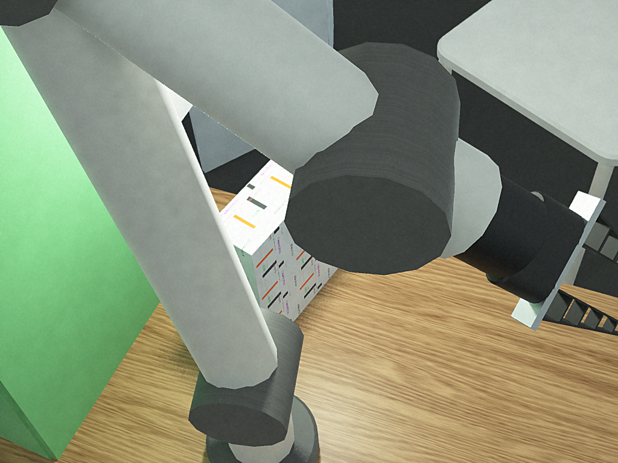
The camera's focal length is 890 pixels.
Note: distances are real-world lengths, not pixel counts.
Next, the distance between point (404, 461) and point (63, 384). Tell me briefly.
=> My estimate is 384 millimetres.
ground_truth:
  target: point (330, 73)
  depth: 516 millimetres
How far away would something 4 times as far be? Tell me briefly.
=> Going by the figure you gave, it's 2064 millimetres.
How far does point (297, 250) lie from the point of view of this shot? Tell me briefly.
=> The camera is 1072 millimetres from point (297, 250).
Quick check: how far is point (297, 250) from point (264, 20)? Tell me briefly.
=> 589 millimetres
